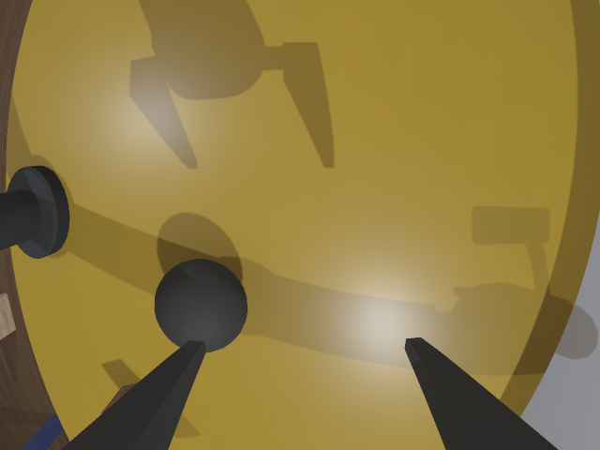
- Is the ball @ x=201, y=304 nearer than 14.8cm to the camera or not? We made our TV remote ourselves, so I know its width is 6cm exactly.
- nope
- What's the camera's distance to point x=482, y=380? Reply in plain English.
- The range from the camera to point x=482, y=380 is 24.9cm.
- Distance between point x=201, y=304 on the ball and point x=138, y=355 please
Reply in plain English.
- Going straight from point x=201, y=304 on the ball to point x=138, y=355 covers 15.4cm.
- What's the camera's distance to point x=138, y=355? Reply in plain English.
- The range from the camera to point x=138, y=355 is 25.9cm.
